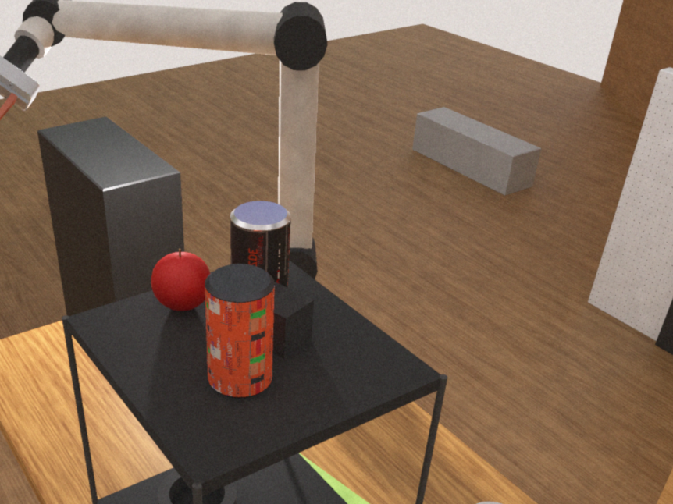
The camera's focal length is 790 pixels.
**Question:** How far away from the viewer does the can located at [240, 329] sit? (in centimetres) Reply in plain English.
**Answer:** Its depth is about 73.8 centimeters.

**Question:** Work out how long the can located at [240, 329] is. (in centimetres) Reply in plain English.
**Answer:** Probably 13.2 centimeters.

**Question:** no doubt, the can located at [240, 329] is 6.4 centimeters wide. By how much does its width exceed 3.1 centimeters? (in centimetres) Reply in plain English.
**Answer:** That would be 3.3 centimeters.

